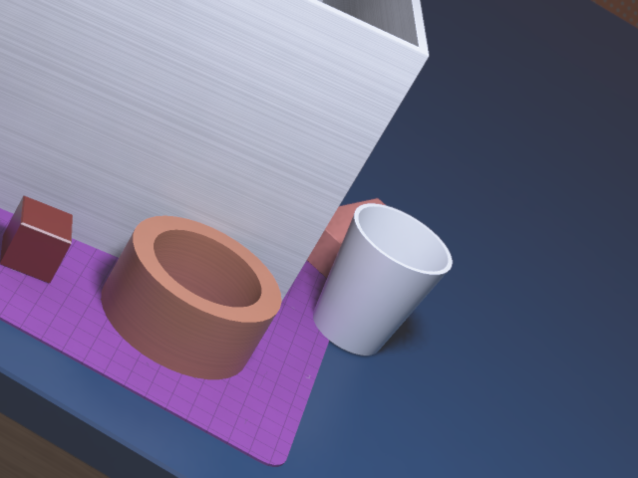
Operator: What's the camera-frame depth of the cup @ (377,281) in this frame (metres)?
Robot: 1.47 m
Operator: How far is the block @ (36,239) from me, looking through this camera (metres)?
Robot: 1.37 m
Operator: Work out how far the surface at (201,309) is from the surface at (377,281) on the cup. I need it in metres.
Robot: 0.16 m
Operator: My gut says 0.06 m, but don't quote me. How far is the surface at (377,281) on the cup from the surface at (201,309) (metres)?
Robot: 0.16 m
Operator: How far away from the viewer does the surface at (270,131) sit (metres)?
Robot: 1.42 m
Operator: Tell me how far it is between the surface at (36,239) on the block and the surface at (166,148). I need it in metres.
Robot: 0.11 m
